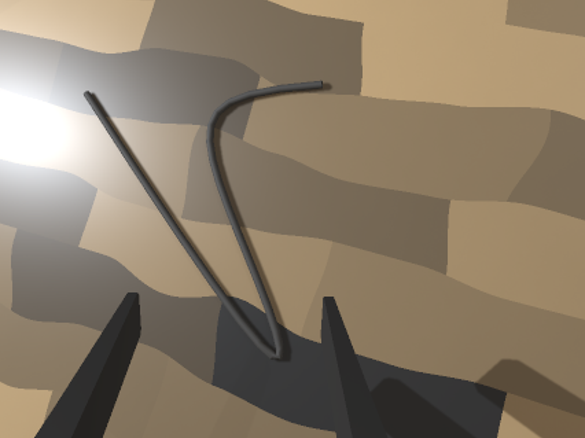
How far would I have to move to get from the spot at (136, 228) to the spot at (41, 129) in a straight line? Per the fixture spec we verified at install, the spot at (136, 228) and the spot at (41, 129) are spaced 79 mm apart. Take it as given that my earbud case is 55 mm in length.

79 mm

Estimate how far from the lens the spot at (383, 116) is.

233 mm

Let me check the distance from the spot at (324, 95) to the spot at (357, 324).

101 mm

